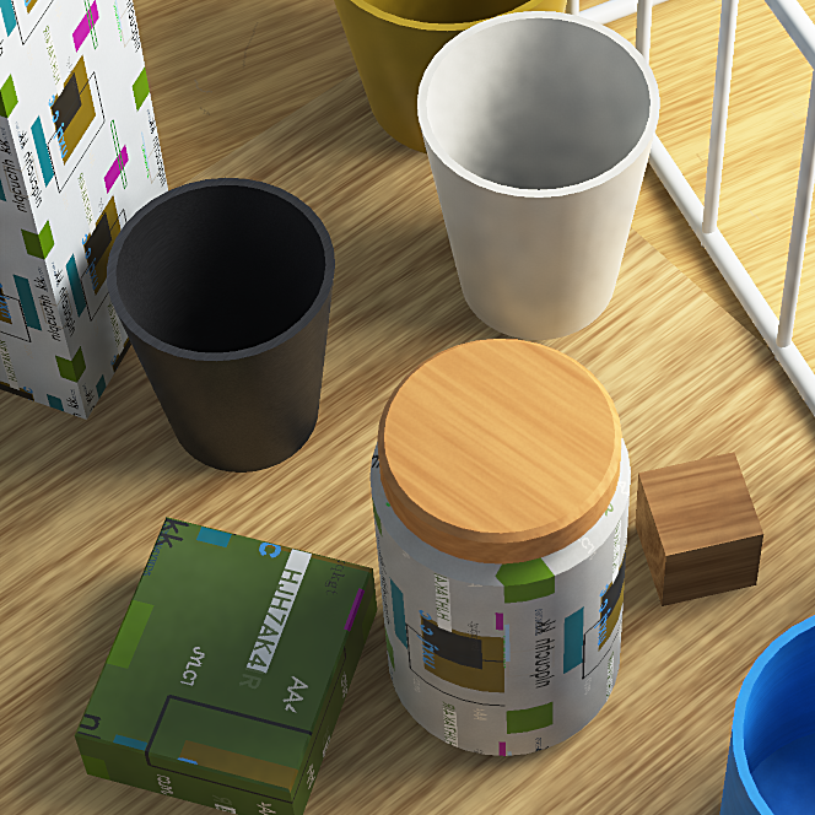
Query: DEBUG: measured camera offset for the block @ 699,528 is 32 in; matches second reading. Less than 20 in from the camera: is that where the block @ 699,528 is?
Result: no
